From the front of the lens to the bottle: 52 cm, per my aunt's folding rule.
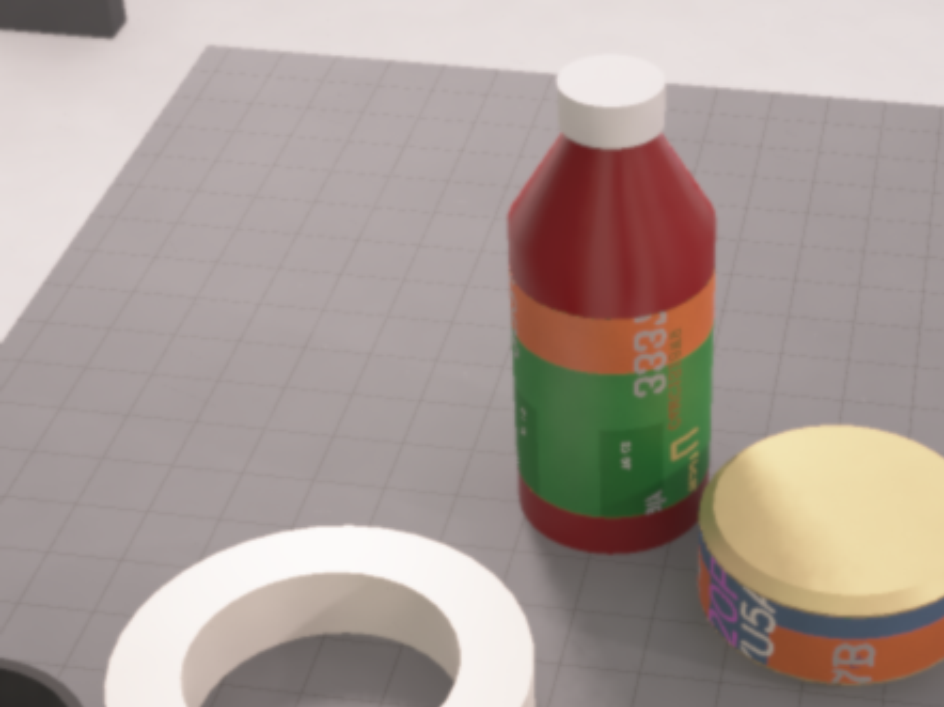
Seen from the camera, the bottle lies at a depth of 52 cm.
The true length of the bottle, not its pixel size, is 13 cm.
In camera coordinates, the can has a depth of 52 cm.
